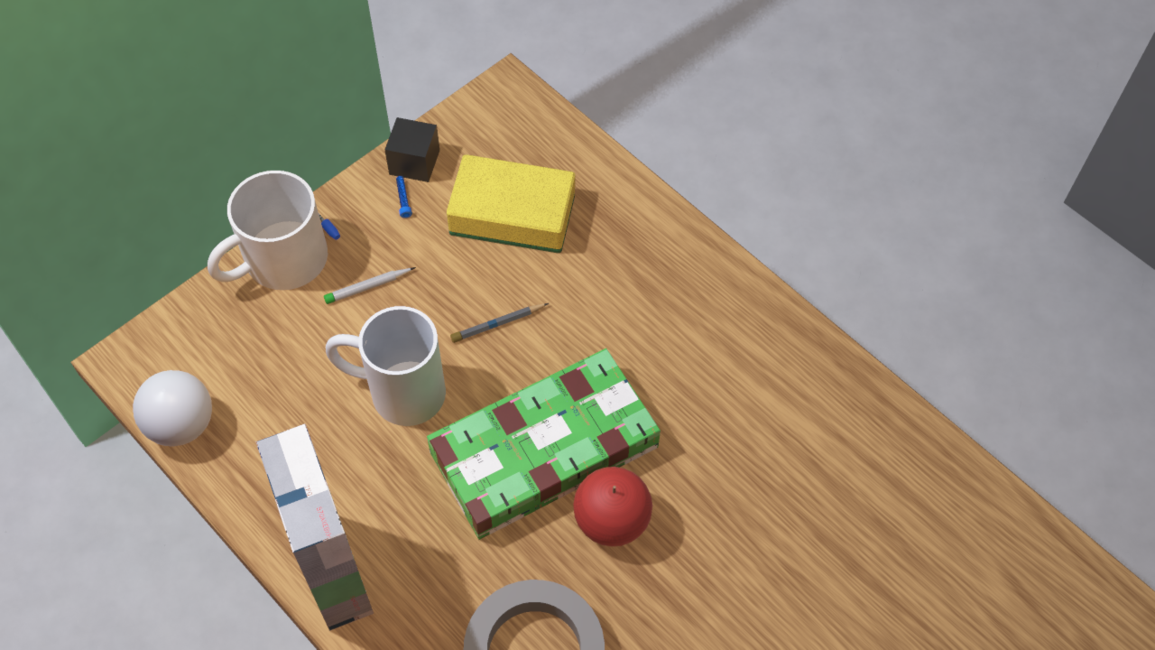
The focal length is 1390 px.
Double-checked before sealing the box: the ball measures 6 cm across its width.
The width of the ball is 6 cm.
